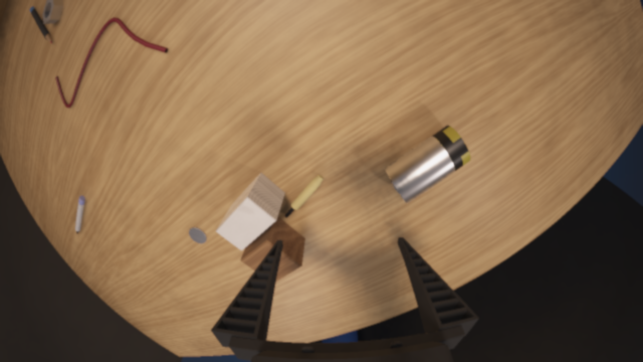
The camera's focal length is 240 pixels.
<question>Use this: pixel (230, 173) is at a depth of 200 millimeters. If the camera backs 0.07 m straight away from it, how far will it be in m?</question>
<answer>0.27 m</answer>
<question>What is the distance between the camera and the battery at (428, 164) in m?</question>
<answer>0.158 m</answer>
